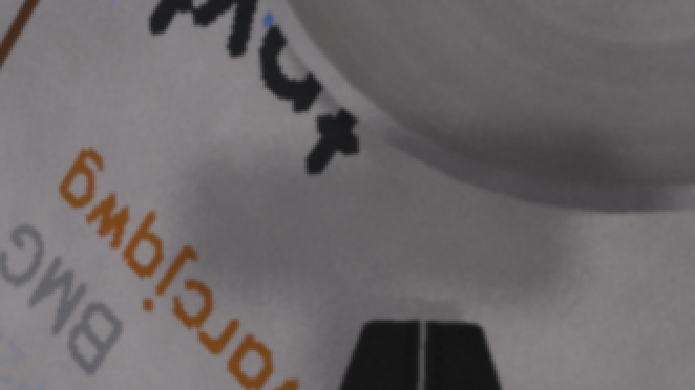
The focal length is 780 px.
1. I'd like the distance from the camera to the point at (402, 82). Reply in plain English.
Roughly 4.6 inches from the viewpoint.
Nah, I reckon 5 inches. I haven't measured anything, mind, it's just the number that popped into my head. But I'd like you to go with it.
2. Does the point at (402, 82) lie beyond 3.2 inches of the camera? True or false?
True
